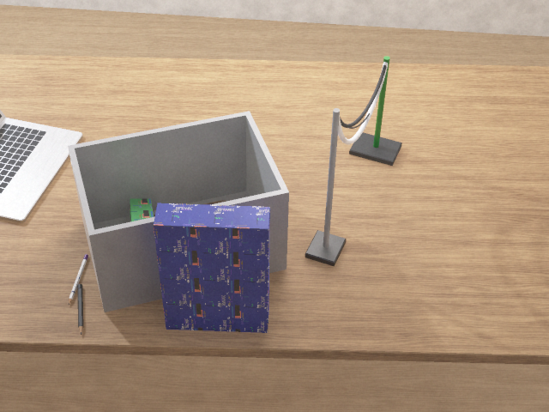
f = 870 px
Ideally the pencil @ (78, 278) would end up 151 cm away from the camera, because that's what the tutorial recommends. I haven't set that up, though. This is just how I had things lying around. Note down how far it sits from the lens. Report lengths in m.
~1.76 m
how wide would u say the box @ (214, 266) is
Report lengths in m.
~0.2 m
